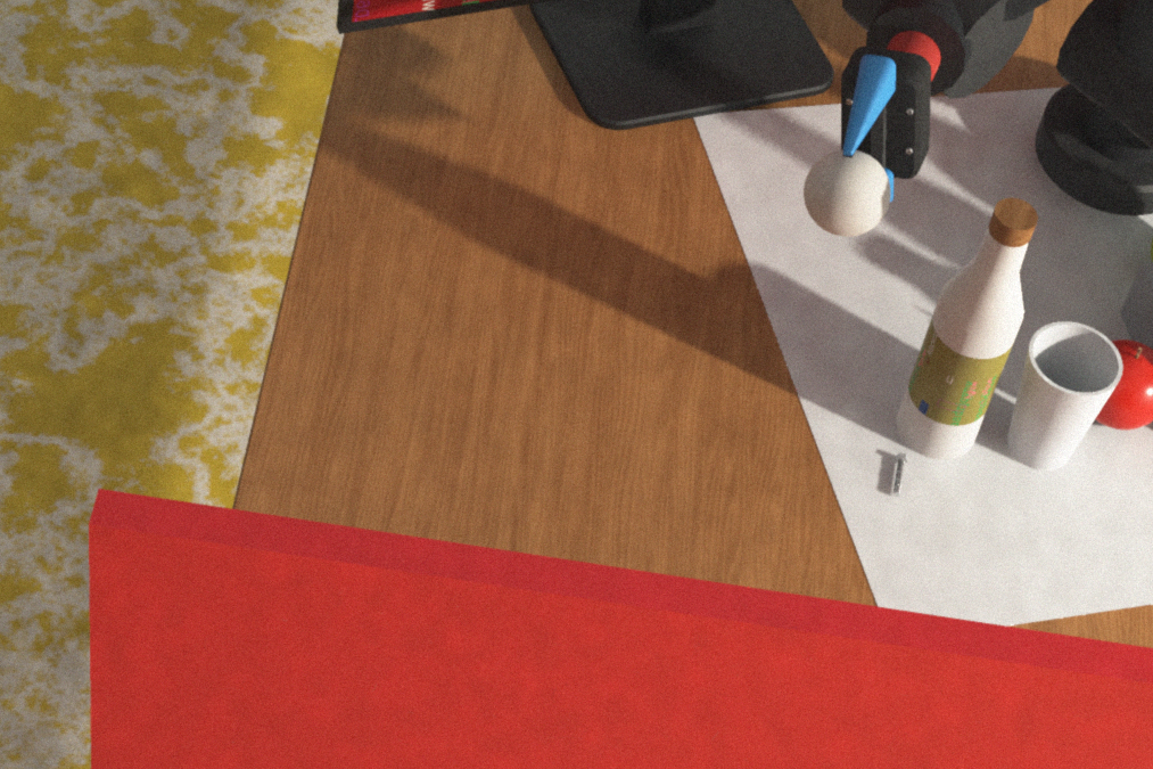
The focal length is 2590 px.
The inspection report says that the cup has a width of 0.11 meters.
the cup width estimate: 0.11 meters.
